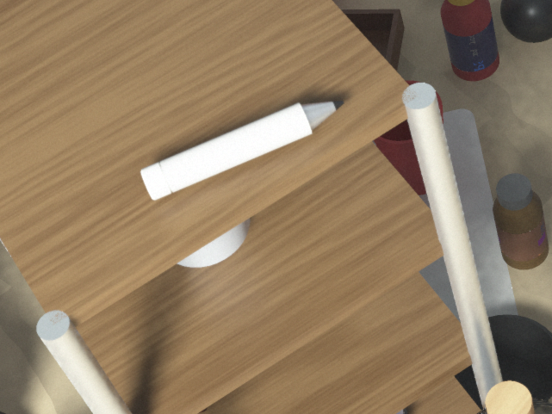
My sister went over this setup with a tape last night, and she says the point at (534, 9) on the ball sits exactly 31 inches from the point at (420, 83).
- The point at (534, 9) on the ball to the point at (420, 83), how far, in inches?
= 31
